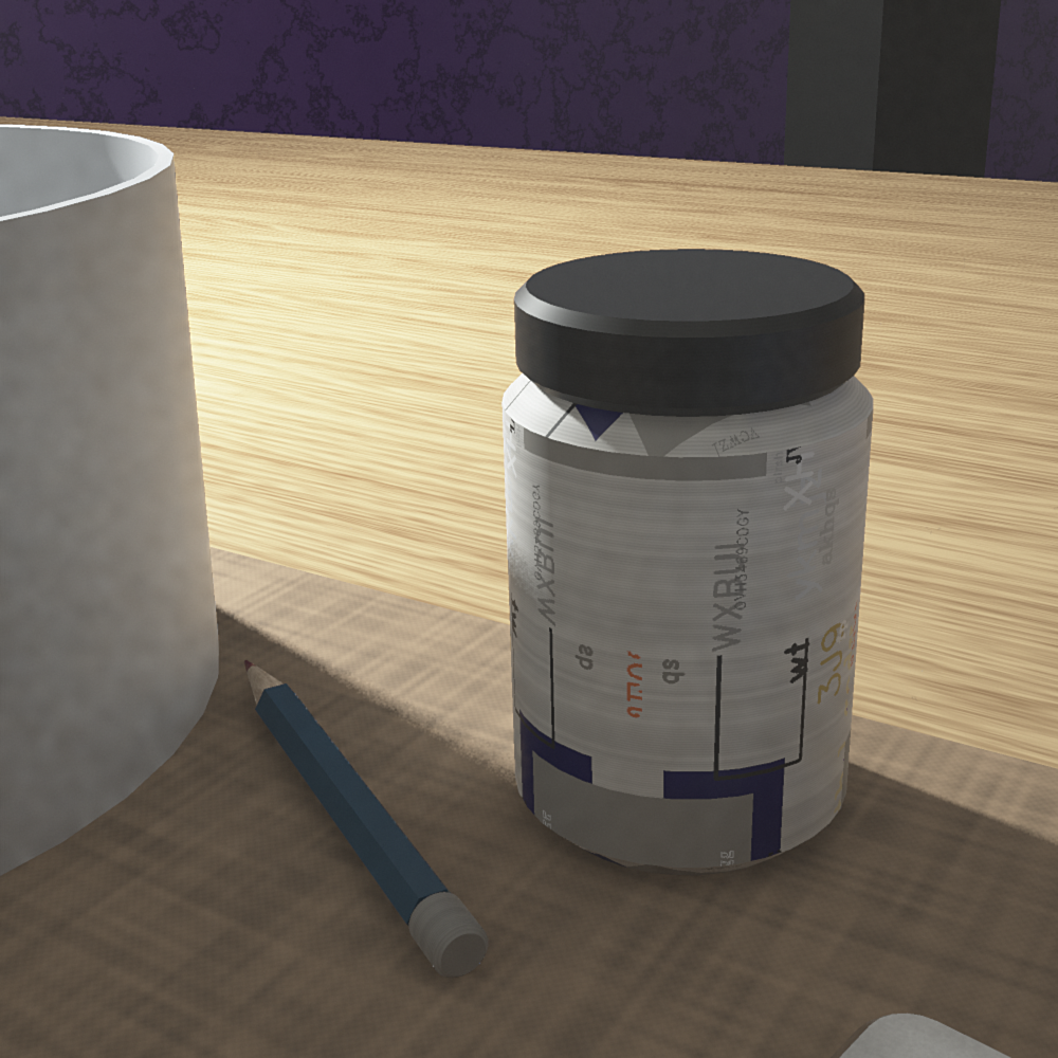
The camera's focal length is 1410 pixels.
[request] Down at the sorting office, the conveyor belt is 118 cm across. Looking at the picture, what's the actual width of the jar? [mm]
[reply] 60
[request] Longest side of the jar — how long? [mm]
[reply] 111
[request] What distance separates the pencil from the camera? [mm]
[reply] 250
